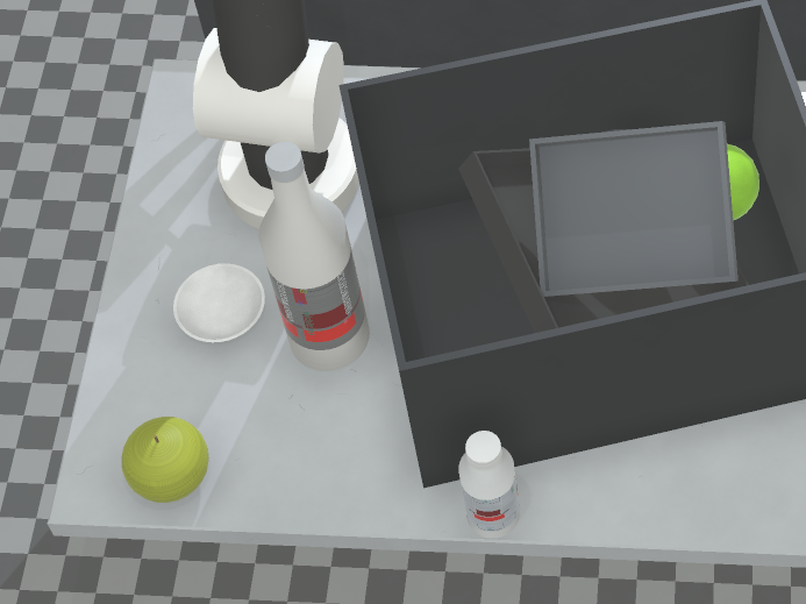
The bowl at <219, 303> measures 8 cm across.
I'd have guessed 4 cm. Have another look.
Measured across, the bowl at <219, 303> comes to 8 cm.
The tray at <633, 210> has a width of 17 cm.
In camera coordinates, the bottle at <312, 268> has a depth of 181 cm.
